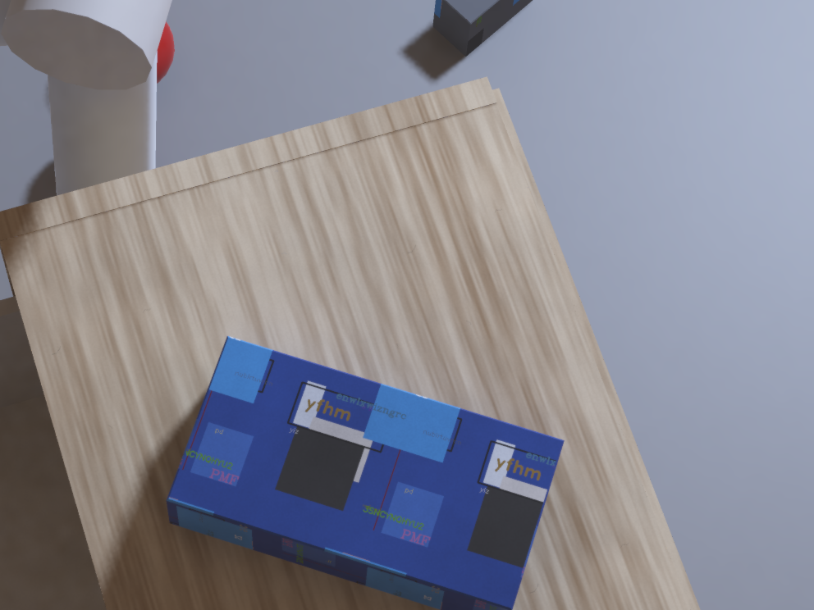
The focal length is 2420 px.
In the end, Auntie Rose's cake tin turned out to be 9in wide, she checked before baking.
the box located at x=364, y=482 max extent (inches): 6
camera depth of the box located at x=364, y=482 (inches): 40.4
